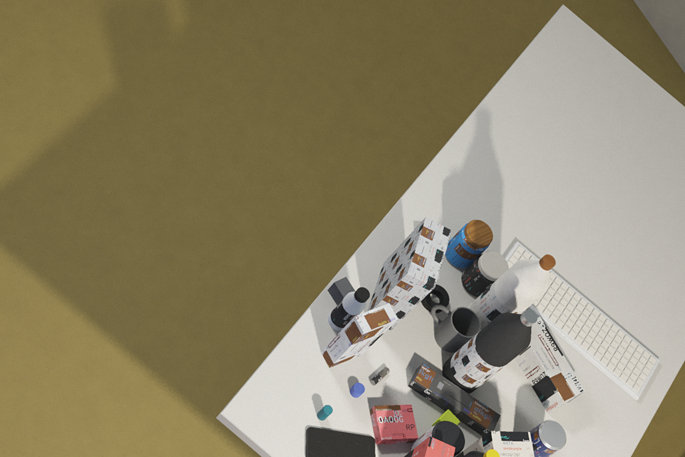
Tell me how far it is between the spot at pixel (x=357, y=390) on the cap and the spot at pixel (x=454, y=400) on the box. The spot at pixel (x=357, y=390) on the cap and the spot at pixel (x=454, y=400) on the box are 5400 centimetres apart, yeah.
About 22 centimetres, going by the photo. Is 5400 centimetres a typo?
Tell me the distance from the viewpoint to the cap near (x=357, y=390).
I'd say 282 centimetres.
